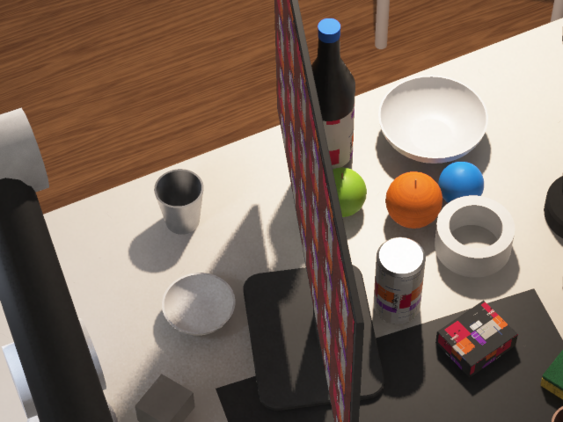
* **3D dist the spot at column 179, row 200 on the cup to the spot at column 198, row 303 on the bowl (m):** 0.18
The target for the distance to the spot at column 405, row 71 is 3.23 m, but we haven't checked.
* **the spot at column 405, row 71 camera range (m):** 3.24
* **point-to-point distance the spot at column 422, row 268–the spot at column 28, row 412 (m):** 0.55
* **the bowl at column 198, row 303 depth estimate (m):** 2.03
